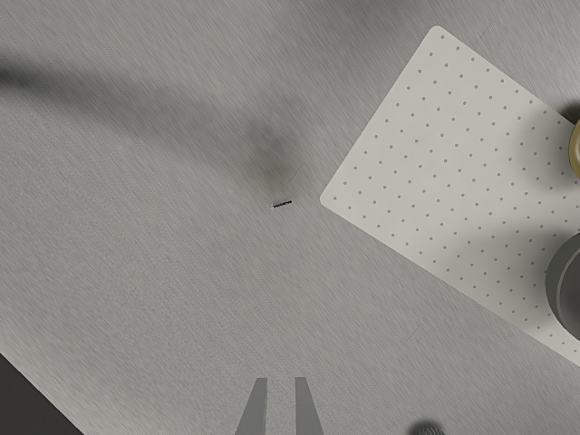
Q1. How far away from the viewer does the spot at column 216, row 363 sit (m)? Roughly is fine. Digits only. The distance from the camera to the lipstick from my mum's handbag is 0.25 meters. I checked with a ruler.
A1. 0.47

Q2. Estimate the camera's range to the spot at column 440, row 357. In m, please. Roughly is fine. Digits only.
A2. 0.47

